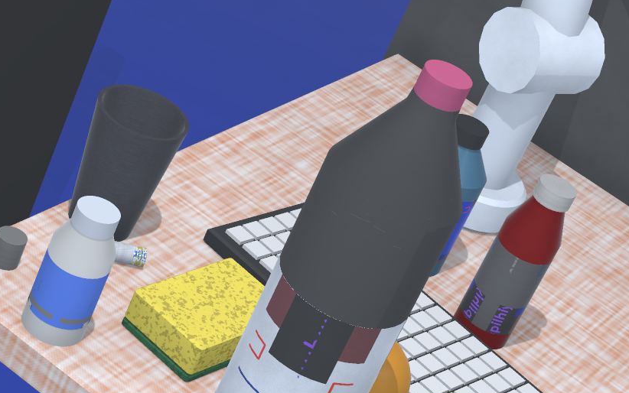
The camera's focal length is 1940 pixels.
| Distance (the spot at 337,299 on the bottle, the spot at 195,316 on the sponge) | 19.9 cm |
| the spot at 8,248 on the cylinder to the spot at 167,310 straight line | 11.9 cm |
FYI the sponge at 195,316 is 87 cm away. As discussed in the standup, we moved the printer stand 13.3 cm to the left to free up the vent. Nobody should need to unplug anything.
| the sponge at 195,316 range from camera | 87 cm |
